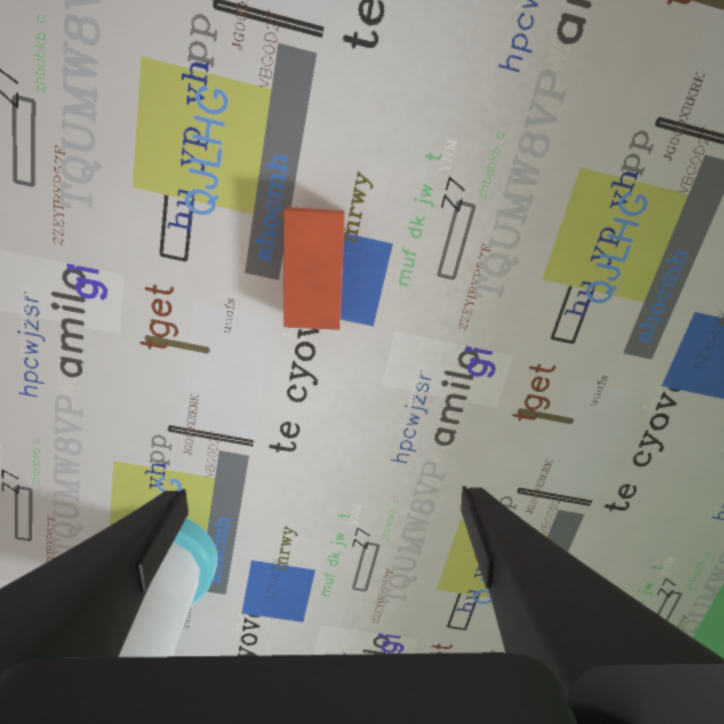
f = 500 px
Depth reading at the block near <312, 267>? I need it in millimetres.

327 millimeters

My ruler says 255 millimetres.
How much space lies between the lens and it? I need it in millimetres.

255 millimeters

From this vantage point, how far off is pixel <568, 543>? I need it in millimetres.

351 millimeters

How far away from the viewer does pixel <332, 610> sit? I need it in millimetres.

366 millimeters

